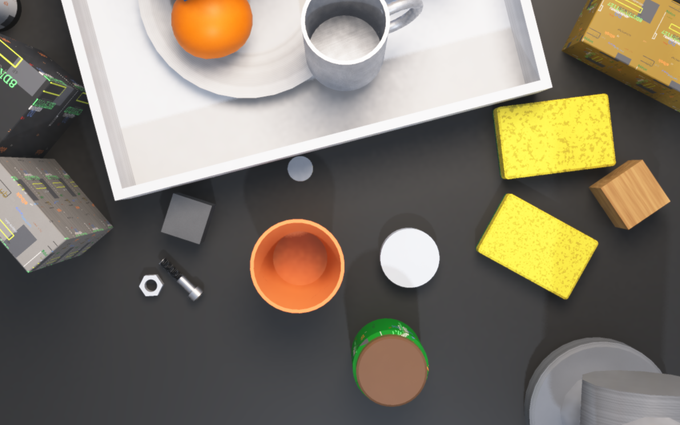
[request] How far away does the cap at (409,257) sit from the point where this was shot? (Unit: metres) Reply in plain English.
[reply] That's 1.004 m.
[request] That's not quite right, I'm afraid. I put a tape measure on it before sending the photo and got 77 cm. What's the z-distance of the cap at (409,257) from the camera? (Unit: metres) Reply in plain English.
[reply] The camera is 0.77 m from the cap at (409,257).
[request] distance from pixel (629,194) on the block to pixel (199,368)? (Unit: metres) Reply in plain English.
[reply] 0.335 m
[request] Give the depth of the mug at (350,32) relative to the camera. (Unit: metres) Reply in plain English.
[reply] That's 0.757 m.
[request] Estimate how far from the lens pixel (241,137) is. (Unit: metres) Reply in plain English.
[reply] 0.778 m from the camera.
